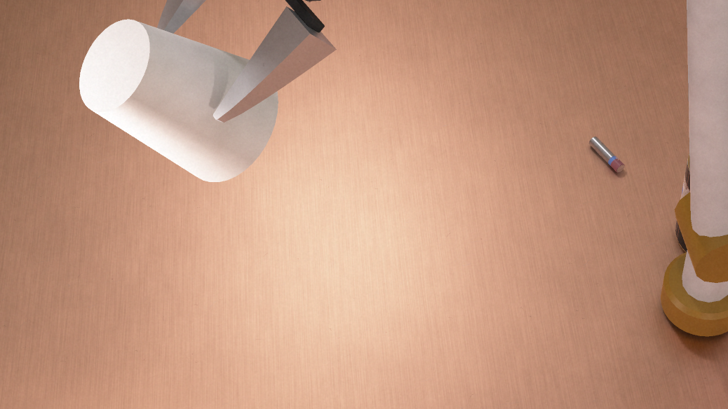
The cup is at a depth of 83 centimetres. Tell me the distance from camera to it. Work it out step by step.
Distance ≈ 83.0 cm (given)
Answer: 83.0 cm
